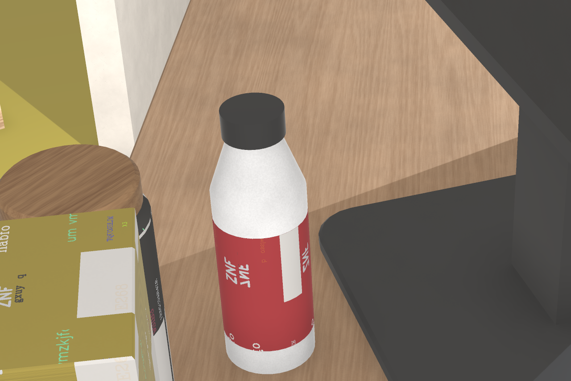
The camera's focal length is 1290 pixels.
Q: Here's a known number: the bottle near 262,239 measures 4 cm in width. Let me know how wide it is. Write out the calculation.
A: True span ≈ 4.0 cm (from the question)
No estimate is needed, so the answer is 4.0 cm.
